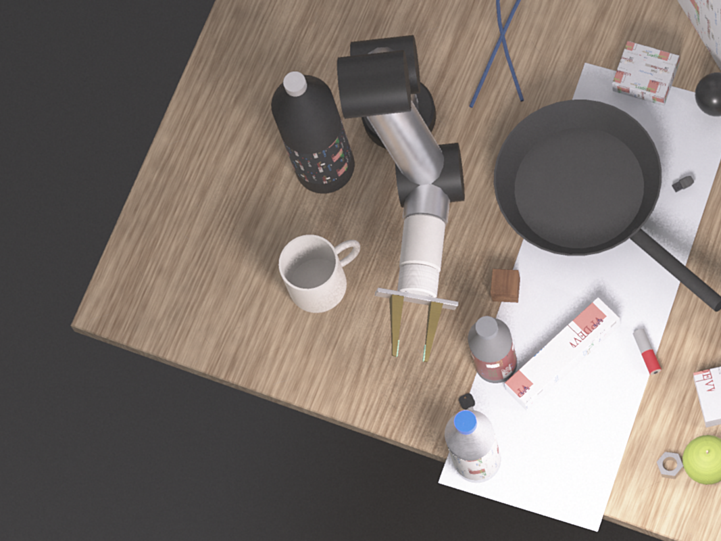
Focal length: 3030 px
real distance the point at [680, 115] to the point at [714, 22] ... 0.17 m
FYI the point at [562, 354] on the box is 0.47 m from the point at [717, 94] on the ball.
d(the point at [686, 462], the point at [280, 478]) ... 1.29 m
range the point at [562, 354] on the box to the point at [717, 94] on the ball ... 0.47 m
